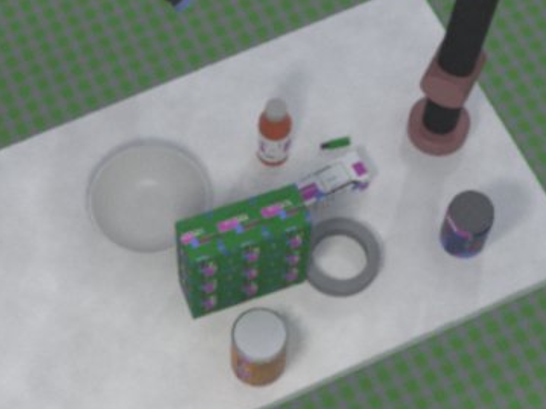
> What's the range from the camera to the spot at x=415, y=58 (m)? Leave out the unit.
2.24
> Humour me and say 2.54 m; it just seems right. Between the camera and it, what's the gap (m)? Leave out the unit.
2.24
